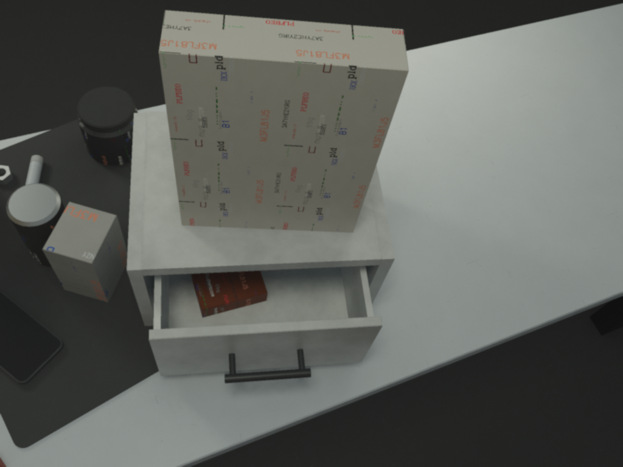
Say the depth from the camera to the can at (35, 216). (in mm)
774 mm

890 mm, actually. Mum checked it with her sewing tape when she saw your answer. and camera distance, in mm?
890 mm

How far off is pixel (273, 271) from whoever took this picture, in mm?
1022 mm

